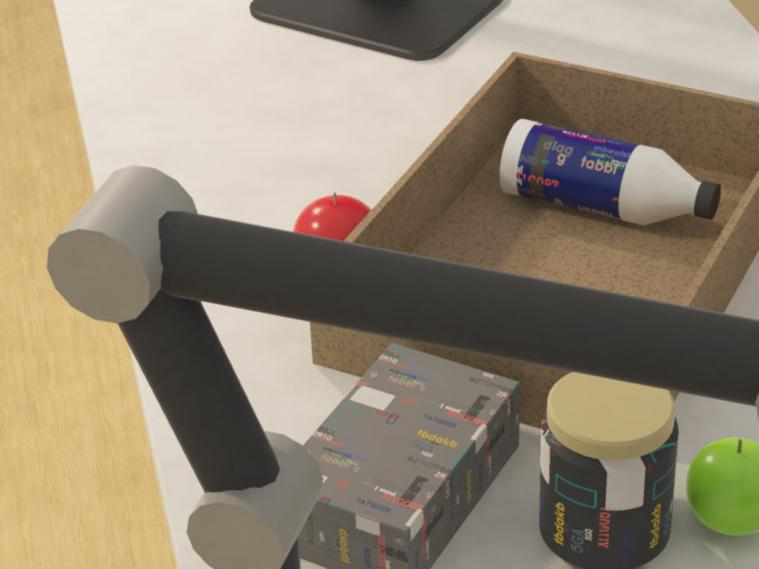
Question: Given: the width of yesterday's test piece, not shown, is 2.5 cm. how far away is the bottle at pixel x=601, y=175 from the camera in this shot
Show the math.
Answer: Actual size ≈ 6.2 cm
Edge pixels: (602, 214), (619, 140)
Size in the image = √((619 − 602)² + (214 − 140)²) = 76 px
Focal length ≈ 1800 px
Distance = focal length × actual size / size in the image = 1800 × 6.2 / 76 = 146.8 cm
